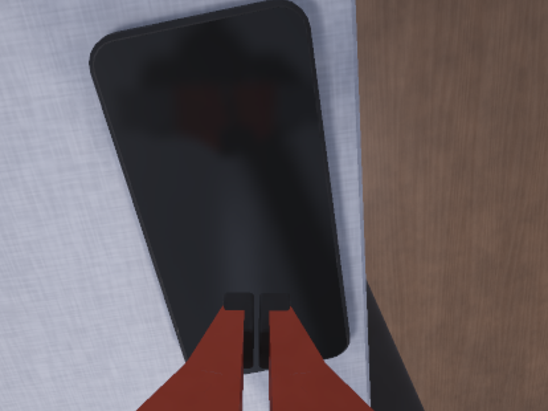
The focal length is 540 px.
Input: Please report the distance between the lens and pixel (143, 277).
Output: Approximately 22.4 centimetres.
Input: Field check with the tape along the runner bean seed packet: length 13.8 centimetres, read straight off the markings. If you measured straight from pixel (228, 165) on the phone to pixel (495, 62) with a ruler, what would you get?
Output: Approximately 91.5 centimetres.
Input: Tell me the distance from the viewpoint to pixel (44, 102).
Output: Approximately 18.8 centimetres.
